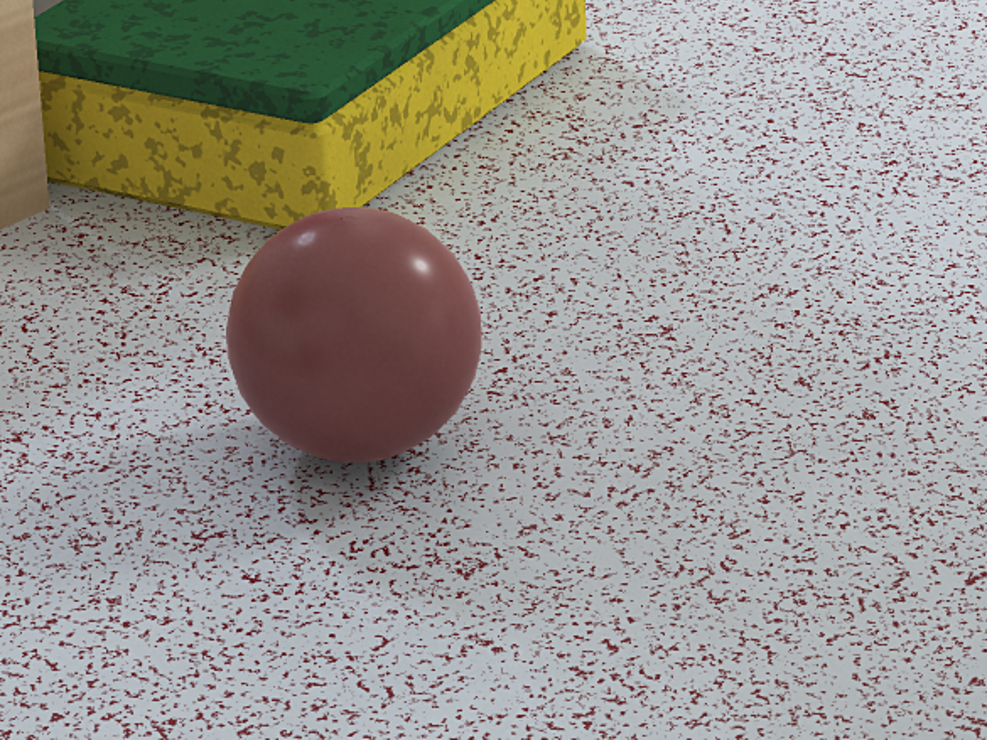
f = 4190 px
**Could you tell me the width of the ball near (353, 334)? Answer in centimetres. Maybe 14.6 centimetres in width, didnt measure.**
3.9 centimetres

